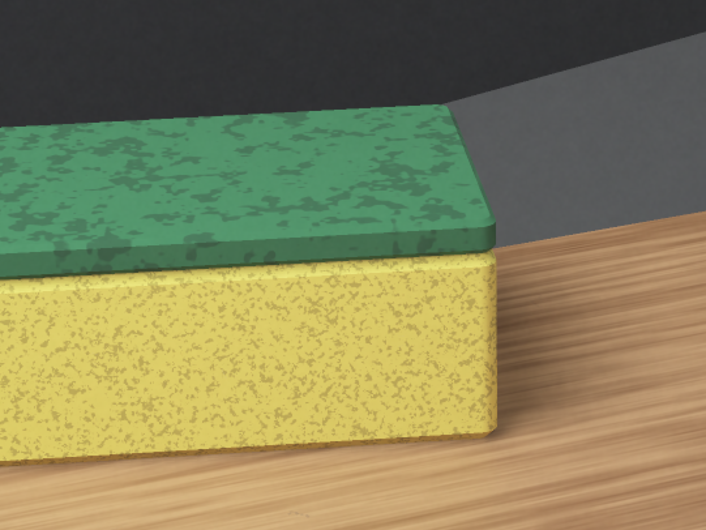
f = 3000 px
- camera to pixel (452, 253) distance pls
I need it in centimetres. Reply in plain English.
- Its depth is about 49.7 cm.
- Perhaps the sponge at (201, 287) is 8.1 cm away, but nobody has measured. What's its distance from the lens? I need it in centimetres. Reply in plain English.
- 49.4 cm or so.
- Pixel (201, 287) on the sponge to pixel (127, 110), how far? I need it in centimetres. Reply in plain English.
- About 52.6 cm.
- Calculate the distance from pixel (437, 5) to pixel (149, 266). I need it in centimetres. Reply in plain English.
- The distance is about 60.7 cm.
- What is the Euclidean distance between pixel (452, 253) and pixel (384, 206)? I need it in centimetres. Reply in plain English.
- About 1.5 cm apart.
